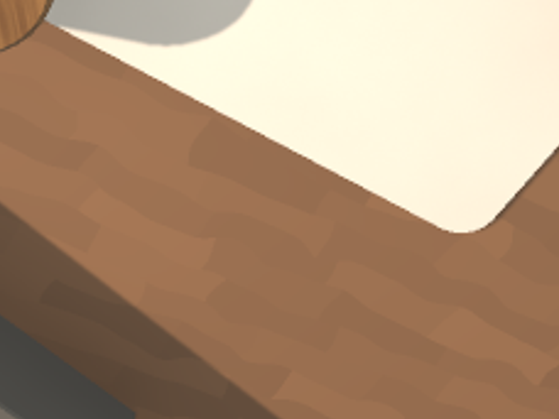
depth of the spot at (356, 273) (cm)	37.2
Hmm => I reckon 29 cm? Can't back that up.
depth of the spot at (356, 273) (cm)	37.2
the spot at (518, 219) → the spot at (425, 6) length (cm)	7.1
